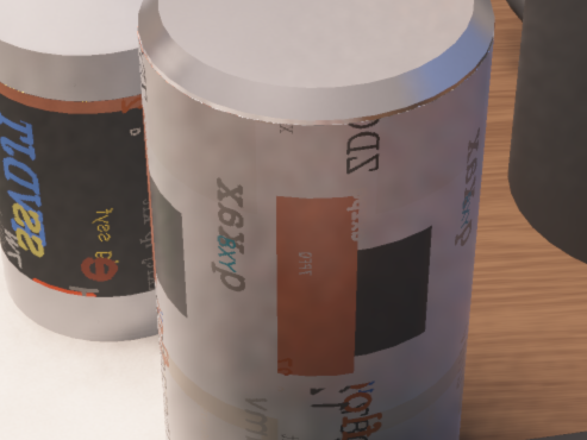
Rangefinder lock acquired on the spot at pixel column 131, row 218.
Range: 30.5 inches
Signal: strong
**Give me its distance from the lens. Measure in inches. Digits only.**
30.5

